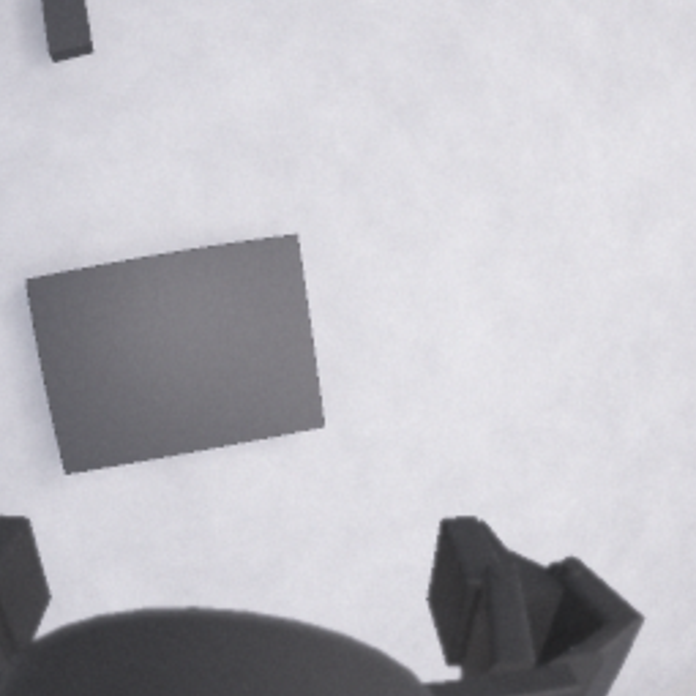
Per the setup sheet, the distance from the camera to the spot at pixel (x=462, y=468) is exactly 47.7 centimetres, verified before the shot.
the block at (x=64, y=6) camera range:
33.5 centimetres
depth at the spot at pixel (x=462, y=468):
47.7 centimetres
